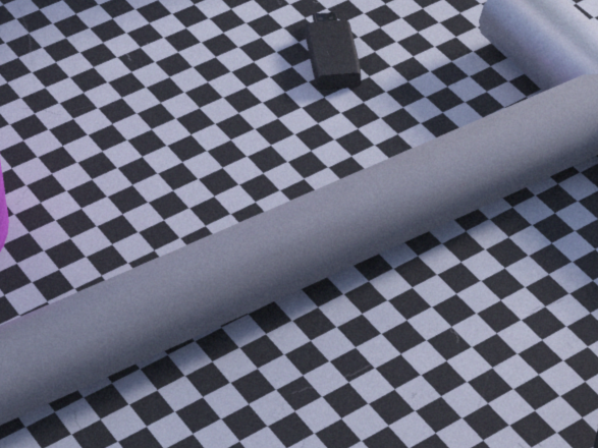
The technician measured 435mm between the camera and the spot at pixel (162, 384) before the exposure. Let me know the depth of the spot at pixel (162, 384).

Measured from the camera, the spot at pixel (162, 384) is 435mm away.

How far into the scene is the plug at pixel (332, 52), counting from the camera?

The distance from the camera to the plug at pixel (332, 52) is 517mm.

